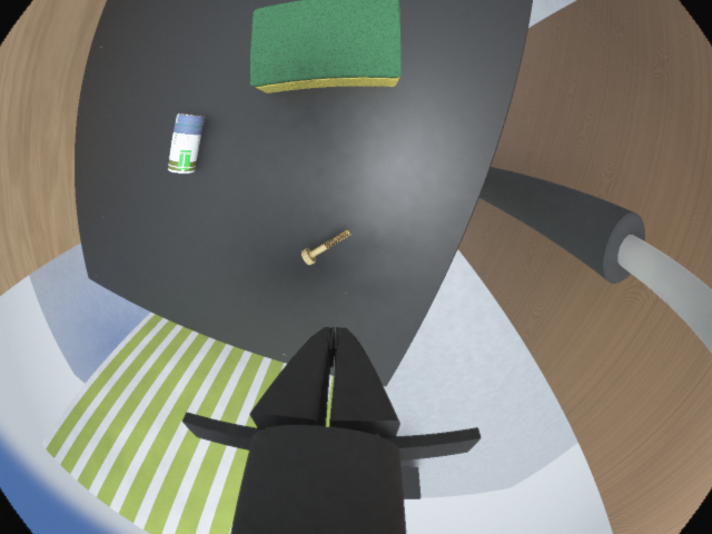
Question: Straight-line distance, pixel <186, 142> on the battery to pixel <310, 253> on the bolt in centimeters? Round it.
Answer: Estimated: 14 cm.

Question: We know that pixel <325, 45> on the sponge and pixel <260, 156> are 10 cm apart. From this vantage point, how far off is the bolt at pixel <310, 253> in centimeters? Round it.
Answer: Depth: 21 cm.

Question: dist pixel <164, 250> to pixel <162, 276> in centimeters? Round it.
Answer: 4 cm

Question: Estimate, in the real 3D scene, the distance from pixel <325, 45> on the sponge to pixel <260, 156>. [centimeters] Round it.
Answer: 10 cm

